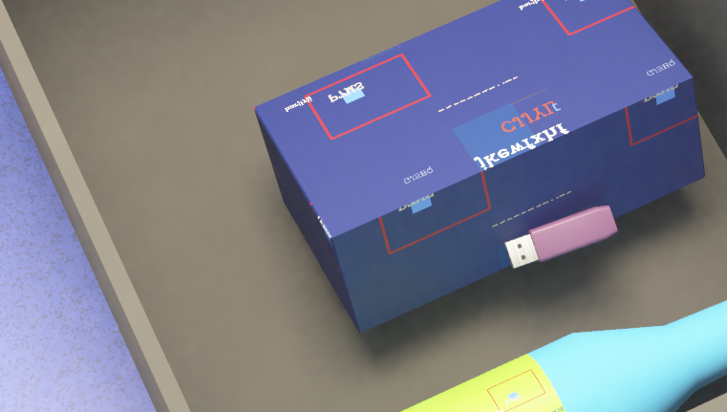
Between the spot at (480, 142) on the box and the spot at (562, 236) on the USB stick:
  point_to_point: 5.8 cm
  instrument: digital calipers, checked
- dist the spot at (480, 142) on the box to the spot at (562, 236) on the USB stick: 5.8 cm.
